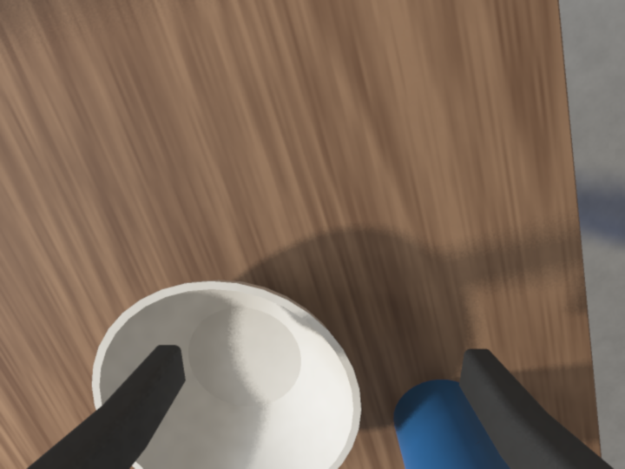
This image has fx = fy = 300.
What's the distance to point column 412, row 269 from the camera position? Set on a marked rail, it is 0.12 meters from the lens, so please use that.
0.12 meters
